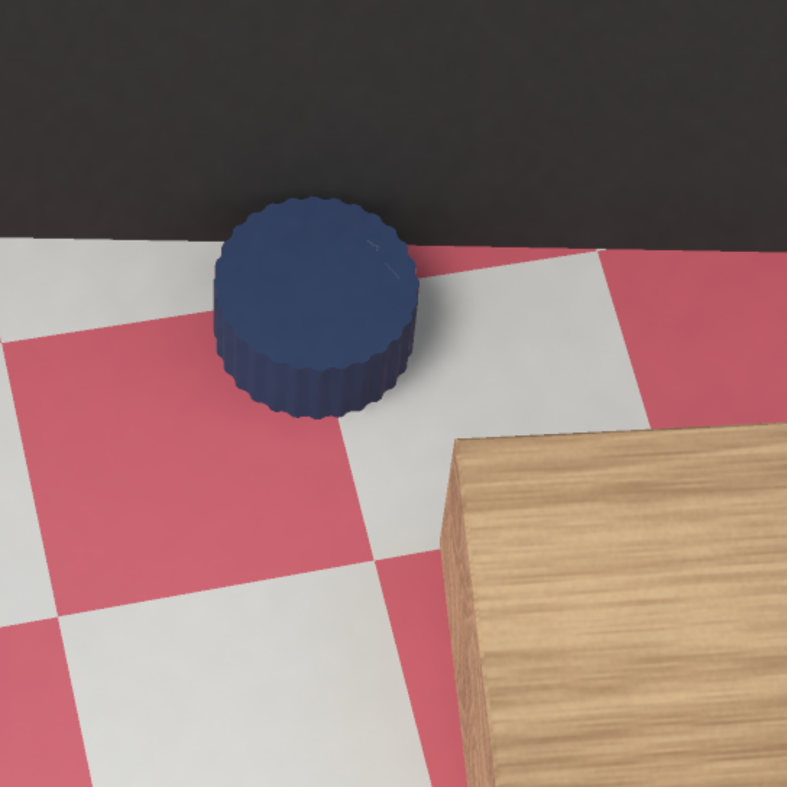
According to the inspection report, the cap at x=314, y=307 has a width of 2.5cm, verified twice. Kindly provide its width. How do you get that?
Physical size: about 2.5 cm, as given
No estimate is needed, so the answer is 2.5 cm.
